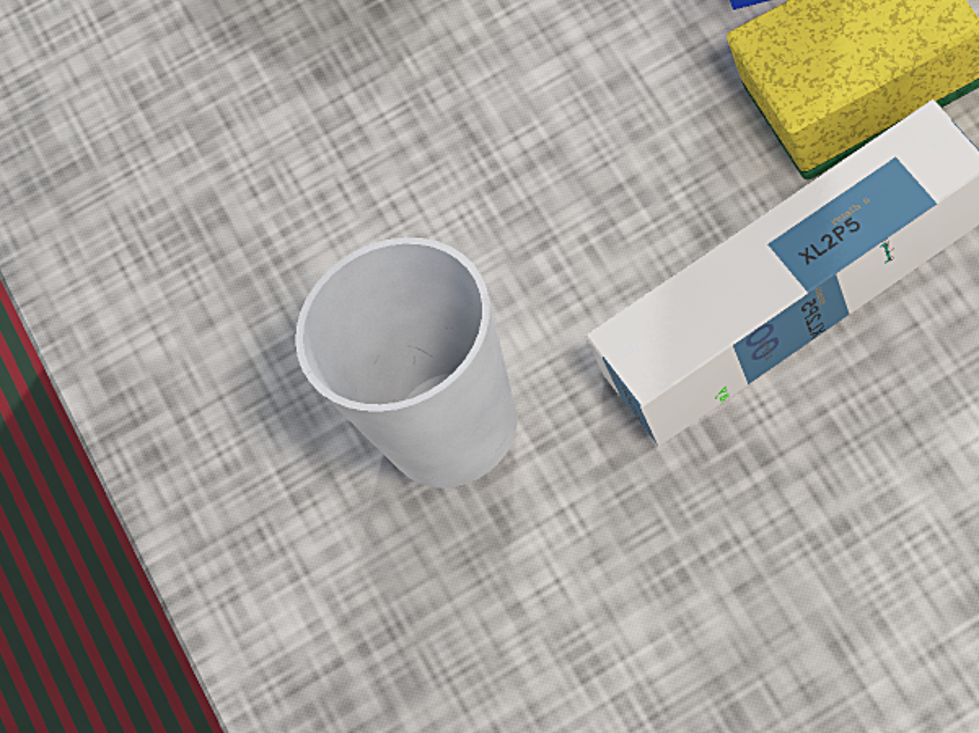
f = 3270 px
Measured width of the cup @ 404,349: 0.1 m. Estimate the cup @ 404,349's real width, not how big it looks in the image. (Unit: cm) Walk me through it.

Actual span = 10.0 cm (given)
There's nothing to calculate: the width is 10.0 cm.
